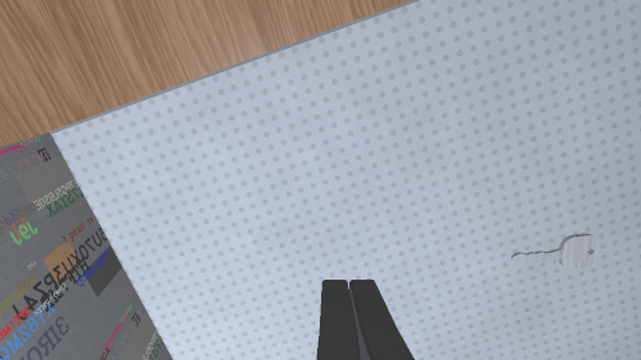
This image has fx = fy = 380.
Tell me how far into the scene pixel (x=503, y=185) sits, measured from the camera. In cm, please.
About 26.1 cm

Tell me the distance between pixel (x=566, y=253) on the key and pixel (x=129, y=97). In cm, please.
About 84 cm

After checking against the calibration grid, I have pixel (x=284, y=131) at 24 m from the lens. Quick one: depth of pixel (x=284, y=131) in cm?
I think there's been a mix-up: it looks like 24 cm, not 24 m.

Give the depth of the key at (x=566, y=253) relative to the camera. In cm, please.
About 27.6 cm

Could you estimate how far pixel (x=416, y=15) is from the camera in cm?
About 22.4 cm

